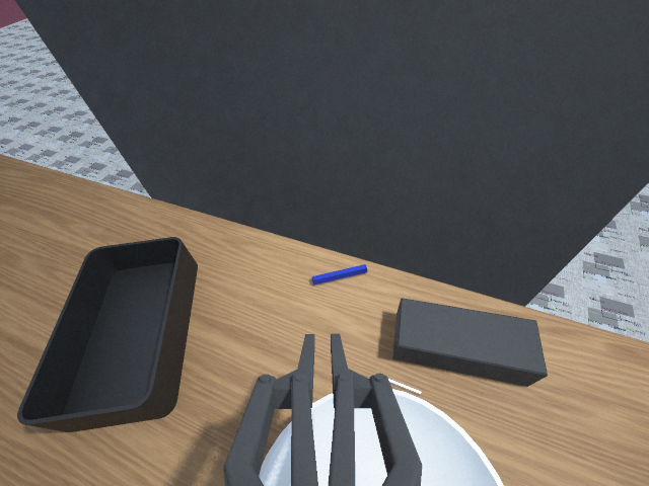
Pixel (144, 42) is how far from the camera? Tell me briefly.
Maybe 60.7cm.
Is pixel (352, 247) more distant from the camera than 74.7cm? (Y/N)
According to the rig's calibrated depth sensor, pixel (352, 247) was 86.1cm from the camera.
Y
